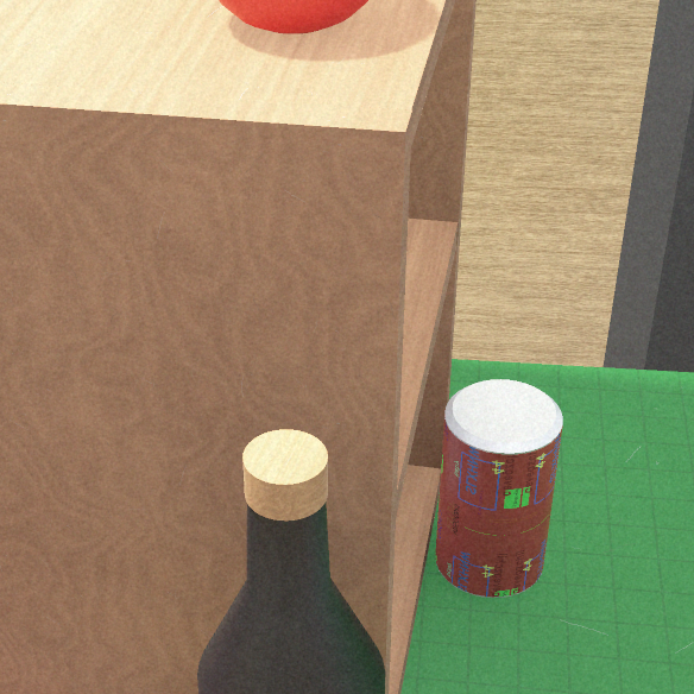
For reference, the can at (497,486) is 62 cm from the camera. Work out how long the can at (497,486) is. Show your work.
Distance from the camera = 62.0 cm (given)
Endpoints: (490, 597), (506, 380)
Apparent size = sqrt((506 - 490)^2 + (597 - 380)^2) = 218 px
Focal length: about 1390 px
Physical size = distance from the camera * apparent size / focal length = 62.0 * 218 / 1390 = 9.7 cm
